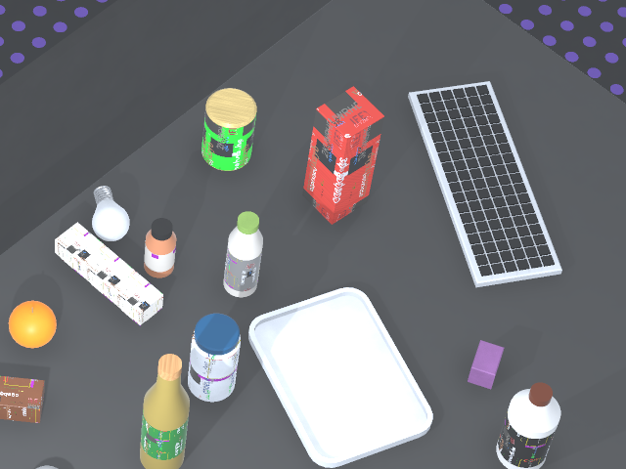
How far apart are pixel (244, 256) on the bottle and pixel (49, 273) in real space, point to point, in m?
0.29
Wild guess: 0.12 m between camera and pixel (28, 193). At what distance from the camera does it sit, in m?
3.51
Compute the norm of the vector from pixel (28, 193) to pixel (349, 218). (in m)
0.51
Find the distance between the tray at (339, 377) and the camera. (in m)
3.2
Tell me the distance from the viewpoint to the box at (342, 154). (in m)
3.22
